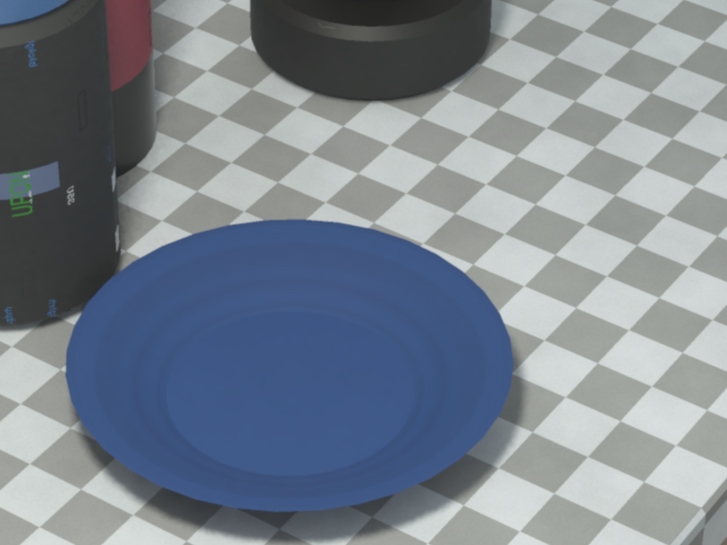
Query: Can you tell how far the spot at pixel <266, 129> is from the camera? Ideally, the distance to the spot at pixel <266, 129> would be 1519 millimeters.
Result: About 1110 millimeters
